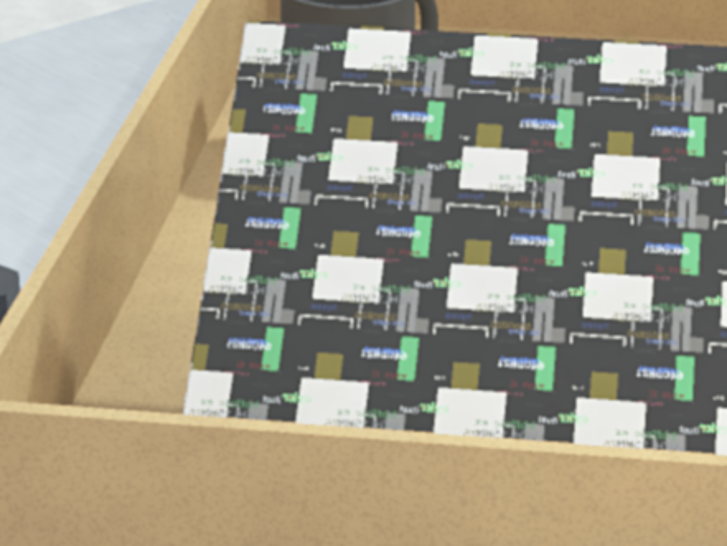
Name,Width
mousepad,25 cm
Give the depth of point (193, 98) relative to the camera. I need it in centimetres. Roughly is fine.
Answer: Close to 109 cm.
